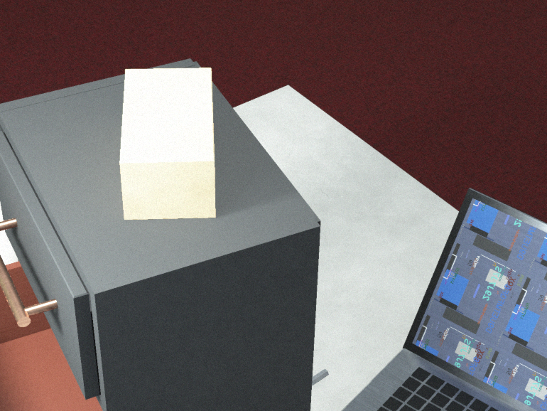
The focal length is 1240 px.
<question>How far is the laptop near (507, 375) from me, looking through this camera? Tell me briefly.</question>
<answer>Somewhere near 1360 mm.</answer>
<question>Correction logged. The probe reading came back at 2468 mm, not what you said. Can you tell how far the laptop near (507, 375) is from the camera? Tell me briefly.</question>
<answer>2468 mm from the camera.</answer>
